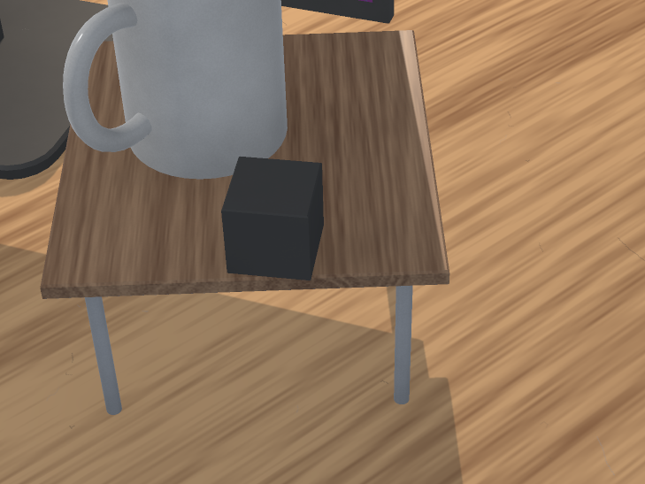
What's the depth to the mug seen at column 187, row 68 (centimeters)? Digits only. 54.4
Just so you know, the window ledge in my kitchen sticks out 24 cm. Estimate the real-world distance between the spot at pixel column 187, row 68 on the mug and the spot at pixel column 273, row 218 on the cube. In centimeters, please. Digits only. 7.8
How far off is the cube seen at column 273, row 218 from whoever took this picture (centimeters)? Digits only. 51.3
